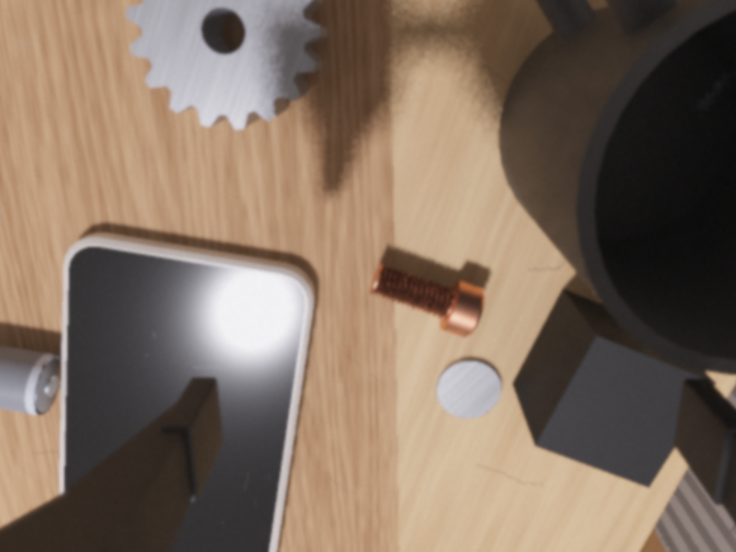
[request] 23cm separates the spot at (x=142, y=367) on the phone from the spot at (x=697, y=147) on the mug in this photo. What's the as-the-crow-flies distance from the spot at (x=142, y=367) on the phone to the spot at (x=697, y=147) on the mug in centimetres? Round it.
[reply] 23cm
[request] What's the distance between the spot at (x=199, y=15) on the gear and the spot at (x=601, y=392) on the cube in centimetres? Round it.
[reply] Approx. 18cm
